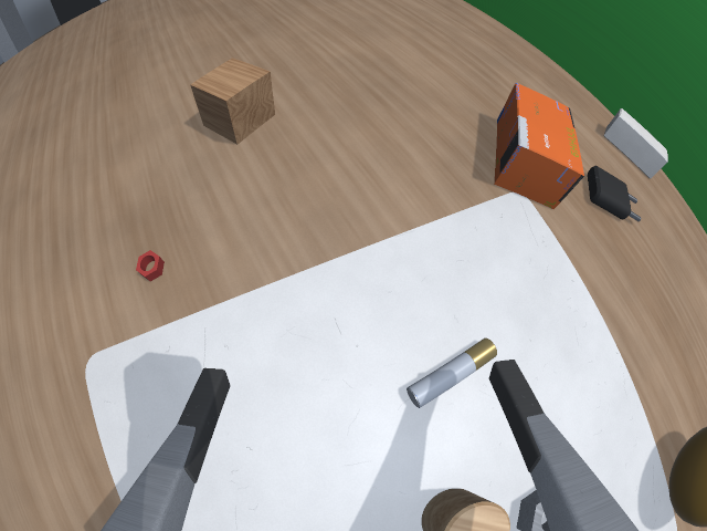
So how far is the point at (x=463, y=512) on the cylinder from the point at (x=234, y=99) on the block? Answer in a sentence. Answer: Measured in 3D, the distance from the point at (x=463, y=512) on the cylinder to the point at (x=234, y=99) on the block is 8.7 inches.
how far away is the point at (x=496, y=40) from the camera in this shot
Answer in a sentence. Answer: The point at (x=496, y=40) is at a depth of 11.5 inches.
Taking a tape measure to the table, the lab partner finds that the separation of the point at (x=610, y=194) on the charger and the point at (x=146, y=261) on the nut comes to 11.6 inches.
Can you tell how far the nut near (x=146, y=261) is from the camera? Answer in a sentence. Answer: The scene depth at the nut near (x=146, y=261) is 5.9 inches.
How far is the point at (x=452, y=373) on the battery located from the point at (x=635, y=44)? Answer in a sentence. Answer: In the real scene, the point at (x=452, y=373) on the battery and the point at (x=635, y=44) are separated by 21 inches, point to point.
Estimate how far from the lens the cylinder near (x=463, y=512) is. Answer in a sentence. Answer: The distance between the lens and the cylinder near (x=463, y=512) is 3.6 inches.
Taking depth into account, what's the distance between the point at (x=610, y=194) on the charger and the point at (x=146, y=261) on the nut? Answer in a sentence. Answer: As the crow flies, the point at (x=610, y=194) on the charger to the point at (x=146, y=261) on the nut is 11.6 inches.
